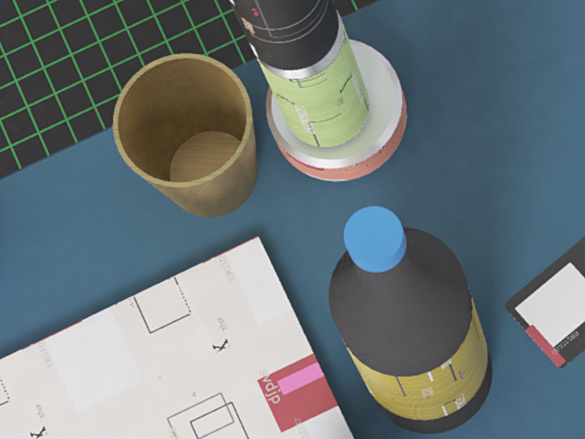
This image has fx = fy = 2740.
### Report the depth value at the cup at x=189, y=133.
The cup at x=189, y=133 sits about 1.72 m away.

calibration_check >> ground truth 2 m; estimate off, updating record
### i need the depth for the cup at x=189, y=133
You said it's 2 m.

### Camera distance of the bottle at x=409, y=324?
The camera is 1.69 m from the bottle at x=409, y=324.

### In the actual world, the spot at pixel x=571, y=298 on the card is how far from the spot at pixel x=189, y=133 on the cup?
It comes to 0.3 m.

